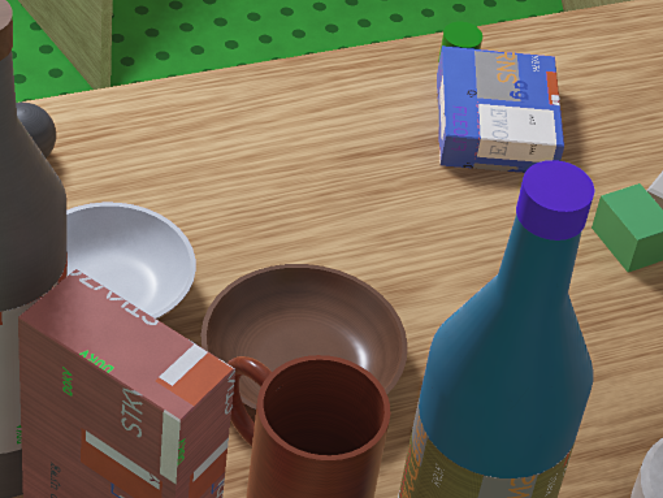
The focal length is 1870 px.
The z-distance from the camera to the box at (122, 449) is 34.1 in.
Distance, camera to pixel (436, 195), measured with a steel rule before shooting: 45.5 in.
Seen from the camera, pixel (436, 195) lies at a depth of 45.5 in.
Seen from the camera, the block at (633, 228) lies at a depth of 43.8 in.
